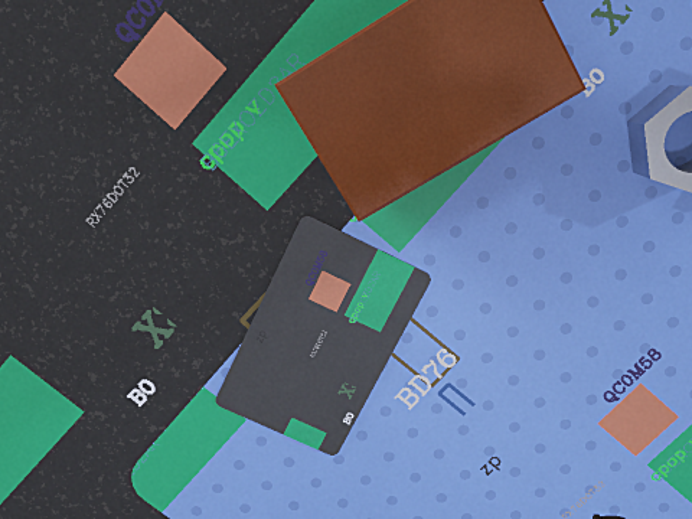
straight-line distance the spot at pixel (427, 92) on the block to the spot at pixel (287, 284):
107 millimeters.
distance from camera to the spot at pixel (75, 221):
256 millimeters.
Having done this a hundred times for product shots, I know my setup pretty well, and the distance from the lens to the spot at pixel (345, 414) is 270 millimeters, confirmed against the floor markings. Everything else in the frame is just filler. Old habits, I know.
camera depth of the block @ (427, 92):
174 millimeters.
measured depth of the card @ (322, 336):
262 millimeters.
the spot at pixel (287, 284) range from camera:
257 millimeters.
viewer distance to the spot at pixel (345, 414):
270 millimeters.
